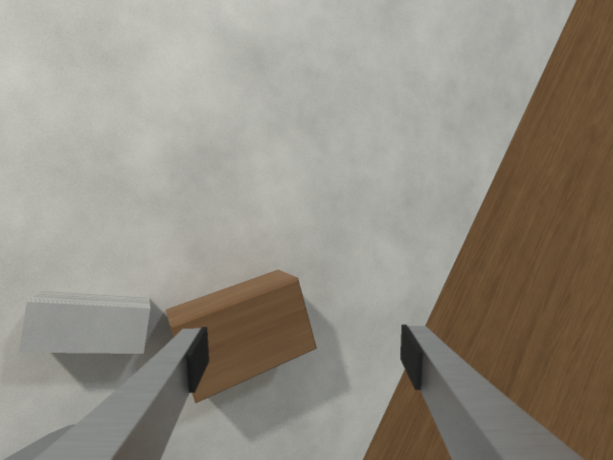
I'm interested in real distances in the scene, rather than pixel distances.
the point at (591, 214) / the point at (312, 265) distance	64.3 inches.
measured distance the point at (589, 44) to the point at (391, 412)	59.1 inches.
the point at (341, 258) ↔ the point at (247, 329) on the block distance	3.9 inches.
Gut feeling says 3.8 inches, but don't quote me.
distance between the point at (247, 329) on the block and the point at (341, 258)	3.9 inches.
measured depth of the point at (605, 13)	58.3 inches.
